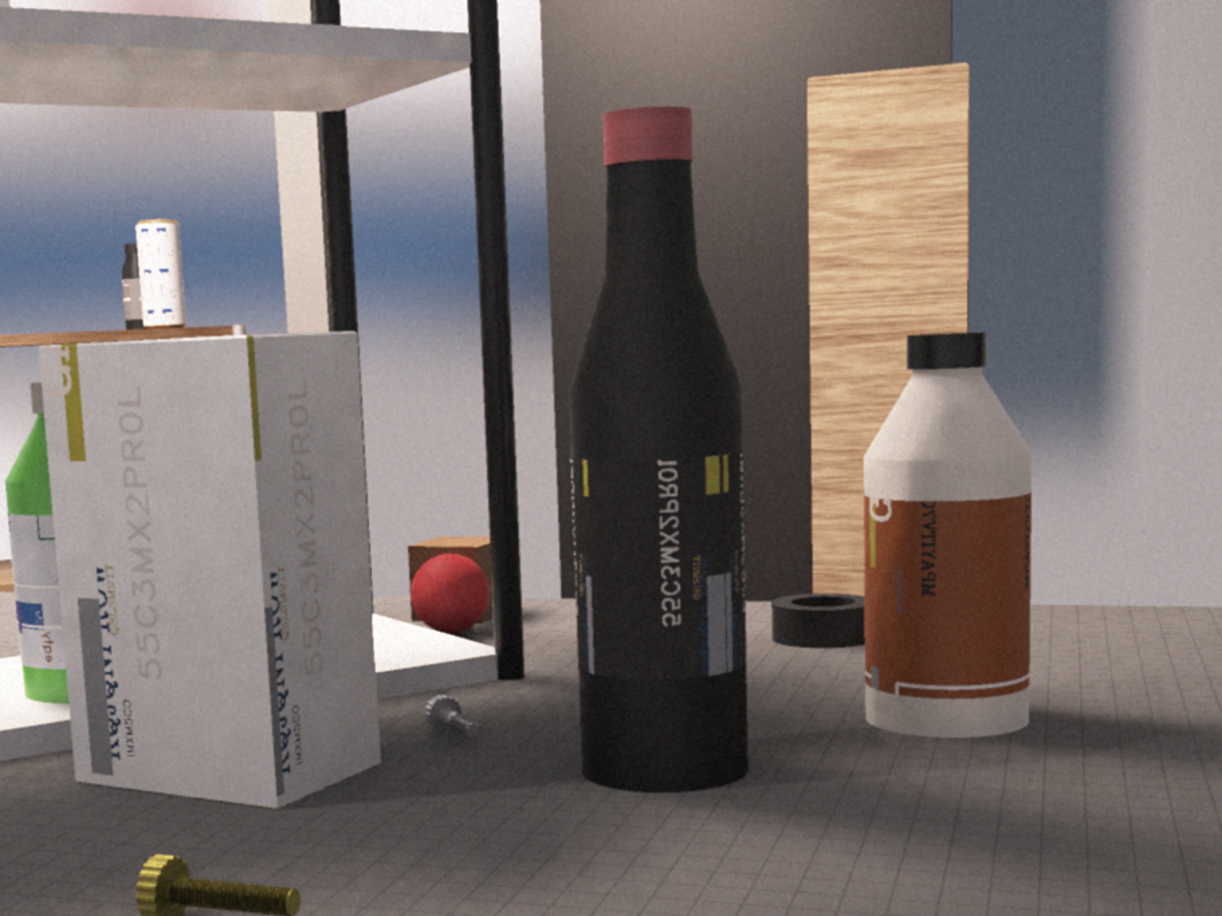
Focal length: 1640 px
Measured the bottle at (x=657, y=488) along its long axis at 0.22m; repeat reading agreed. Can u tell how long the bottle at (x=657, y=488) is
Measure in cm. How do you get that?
Physical span ≈ 22.0 cm, as given
So the length is 22.0 cm.
